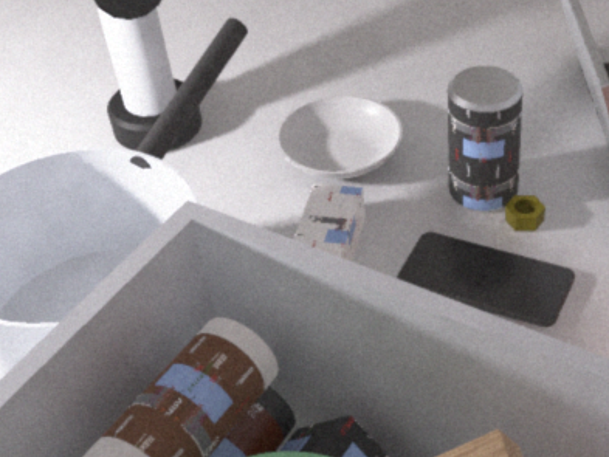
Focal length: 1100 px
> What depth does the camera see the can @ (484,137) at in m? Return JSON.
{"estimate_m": 0.953}
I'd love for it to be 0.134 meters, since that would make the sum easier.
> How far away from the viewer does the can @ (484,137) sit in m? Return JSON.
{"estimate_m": 0.953}
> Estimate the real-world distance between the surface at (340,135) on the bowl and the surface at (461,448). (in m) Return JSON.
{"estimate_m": 0.579}
